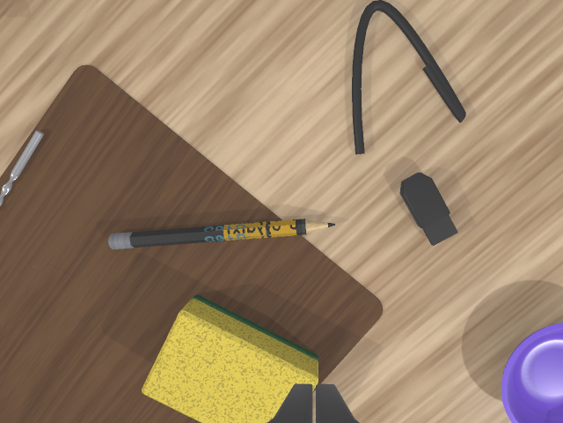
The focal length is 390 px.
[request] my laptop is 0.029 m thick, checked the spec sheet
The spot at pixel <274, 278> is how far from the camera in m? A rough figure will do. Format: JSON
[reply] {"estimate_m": 0.25}
